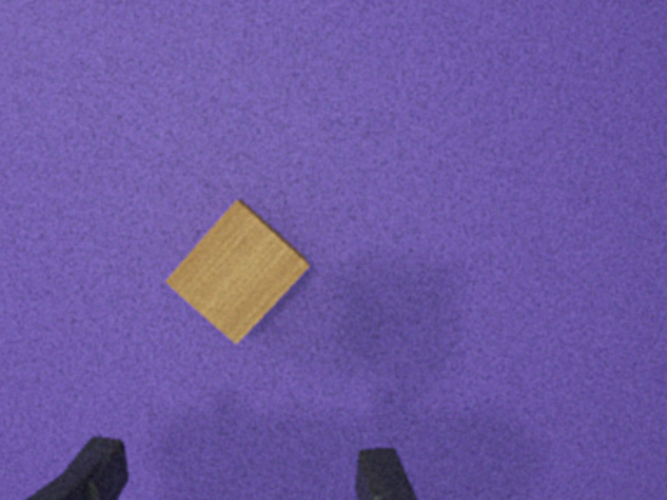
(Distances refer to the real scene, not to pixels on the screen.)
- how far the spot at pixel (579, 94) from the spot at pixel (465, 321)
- 13.7 cm
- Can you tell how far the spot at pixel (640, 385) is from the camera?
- 24.6 cm
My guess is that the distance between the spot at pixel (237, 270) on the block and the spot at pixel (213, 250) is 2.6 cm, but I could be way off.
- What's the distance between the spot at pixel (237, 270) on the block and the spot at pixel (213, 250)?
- 1.3 cm
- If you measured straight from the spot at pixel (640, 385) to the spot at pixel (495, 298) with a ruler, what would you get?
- 13.6 cm
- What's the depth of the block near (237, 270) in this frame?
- 17.9 cm
